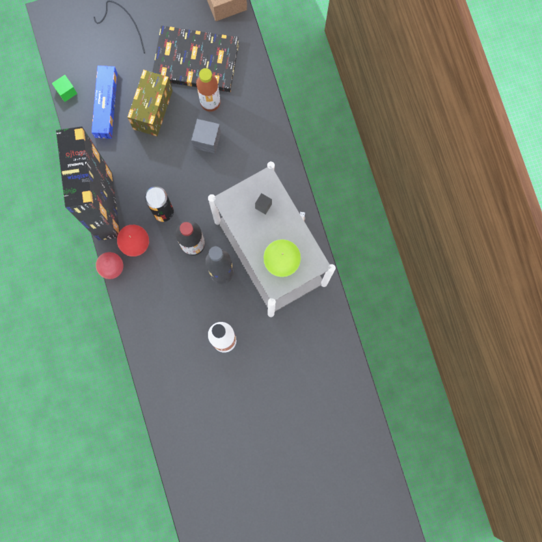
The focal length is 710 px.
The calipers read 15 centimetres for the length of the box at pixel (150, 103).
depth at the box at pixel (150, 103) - 181 centimetres
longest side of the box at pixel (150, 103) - 15 centimetres
